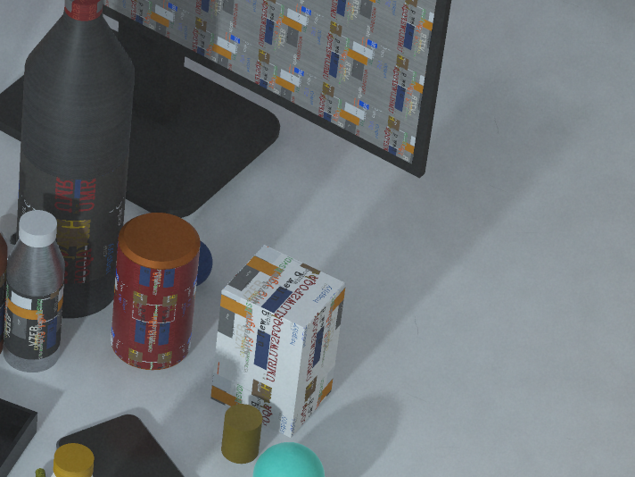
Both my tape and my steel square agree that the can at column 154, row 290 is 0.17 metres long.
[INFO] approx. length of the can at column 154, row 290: 0.17 metres
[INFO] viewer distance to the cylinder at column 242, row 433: 3.61 metres
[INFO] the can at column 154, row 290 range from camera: 3.64 metres
